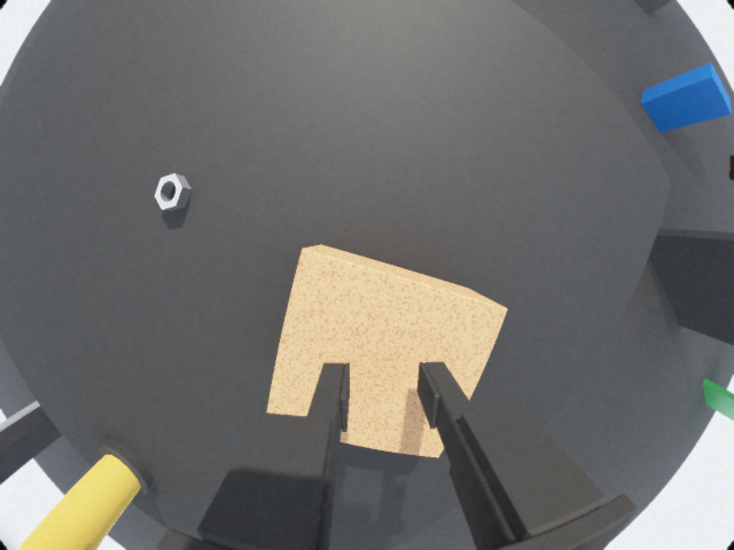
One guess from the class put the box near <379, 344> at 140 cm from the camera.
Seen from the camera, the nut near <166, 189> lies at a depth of 17.8 cm.
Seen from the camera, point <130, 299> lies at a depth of 19.5 cm.
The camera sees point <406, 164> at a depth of 18.5 cm.
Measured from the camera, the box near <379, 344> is 13.6 cm away.
